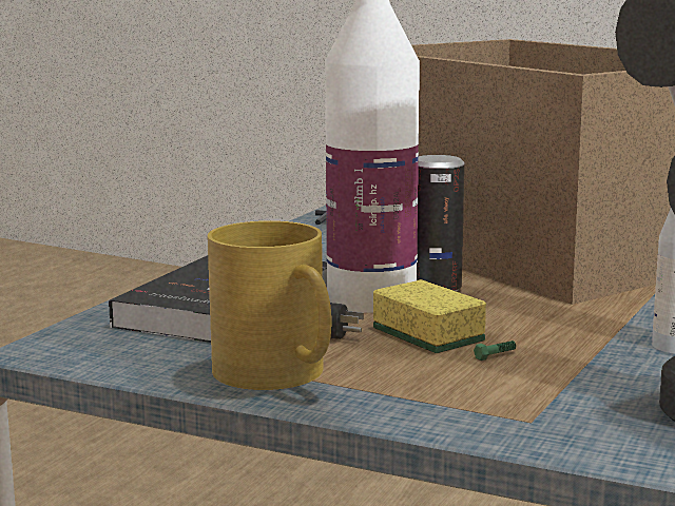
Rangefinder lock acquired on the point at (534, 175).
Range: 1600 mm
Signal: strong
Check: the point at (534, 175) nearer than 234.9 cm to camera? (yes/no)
Yes
